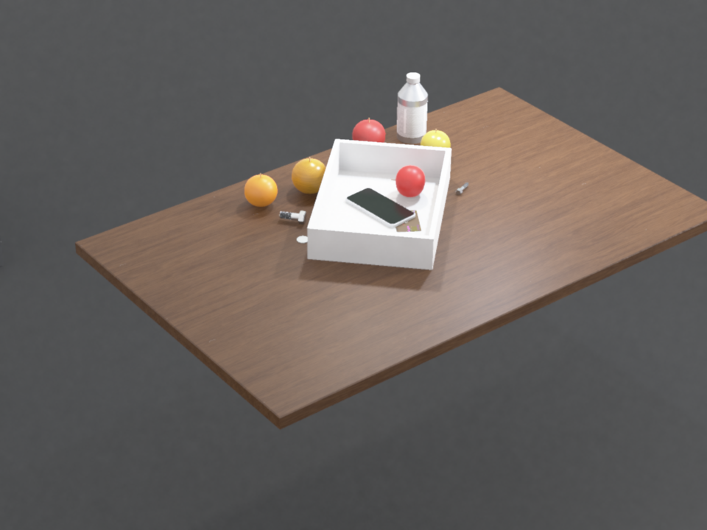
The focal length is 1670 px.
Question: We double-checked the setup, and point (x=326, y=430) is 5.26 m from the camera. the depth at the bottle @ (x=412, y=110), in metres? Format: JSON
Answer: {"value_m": 4.64}

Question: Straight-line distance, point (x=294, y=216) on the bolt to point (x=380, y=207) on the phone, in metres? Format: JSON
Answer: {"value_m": 0.23}

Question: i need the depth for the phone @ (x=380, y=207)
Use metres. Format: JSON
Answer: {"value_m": 4.38}

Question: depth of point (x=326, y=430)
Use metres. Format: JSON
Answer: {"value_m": 5.26}

